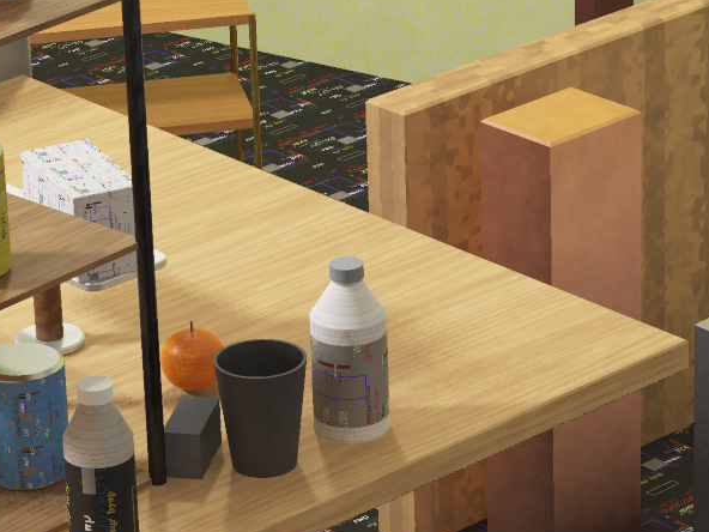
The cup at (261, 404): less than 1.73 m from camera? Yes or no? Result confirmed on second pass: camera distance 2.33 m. No.
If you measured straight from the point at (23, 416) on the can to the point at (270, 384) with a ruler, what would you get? 0.16 m.
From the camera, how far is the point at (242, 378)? 2.32 m.
